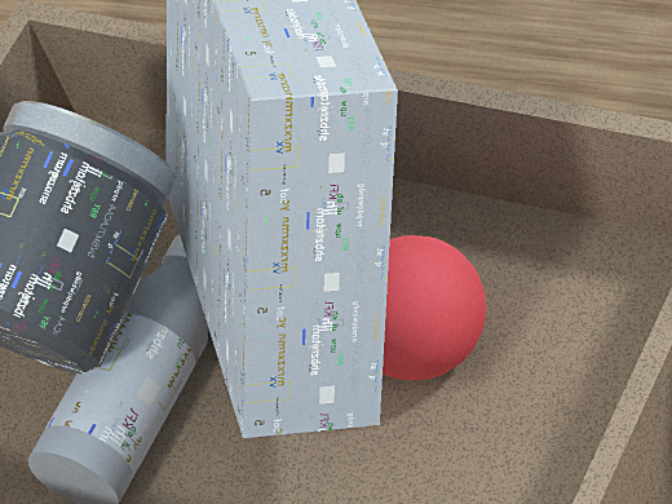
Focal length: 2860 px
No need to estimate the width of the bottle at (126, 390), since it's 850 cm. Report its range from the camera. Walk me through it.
850 cm can't be right, so I'll go by the picture.
Real size ≈ 3.9 cm
Opposite edges: (105, 358), (176, 398)
Size in pixels = √((176 − 105)² + (398 − 358)²) = 81 px
Depth = focal length × real size / size in pixels = 2860 × 3.9 / 81 = 137.7 cm
